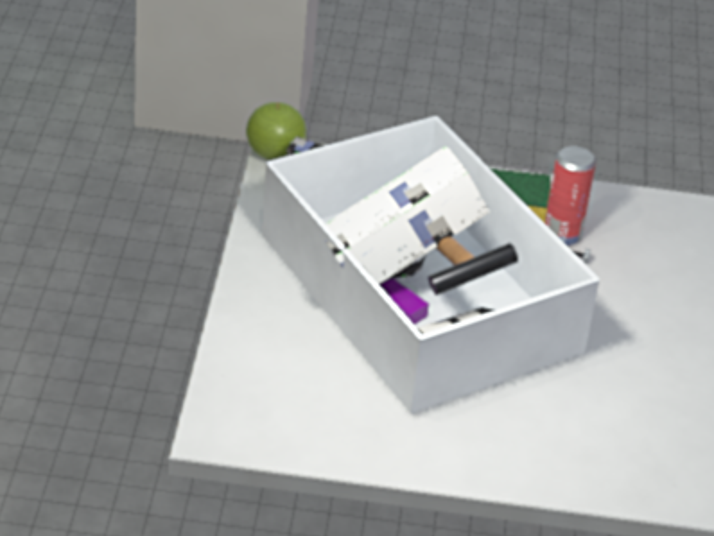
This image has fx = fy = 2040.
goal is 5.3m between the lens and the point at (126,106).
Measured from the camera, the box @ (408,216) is 2.51m away.
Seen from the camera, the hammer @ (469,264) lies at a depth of 2.46m.
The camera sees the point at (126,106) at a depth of 4.15m.
